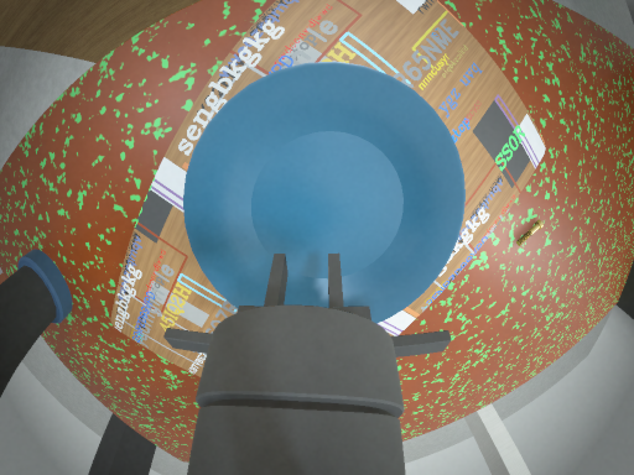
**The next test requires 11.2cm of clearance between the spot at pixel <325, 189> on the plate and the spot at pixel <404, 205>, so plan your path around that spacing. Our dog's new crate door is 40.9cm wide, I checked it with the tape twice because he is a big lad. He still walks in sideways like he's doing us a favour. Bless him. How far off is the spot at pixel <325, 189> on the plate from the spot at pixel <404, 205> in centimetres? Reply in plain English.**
Somewhere around 5.7cm.

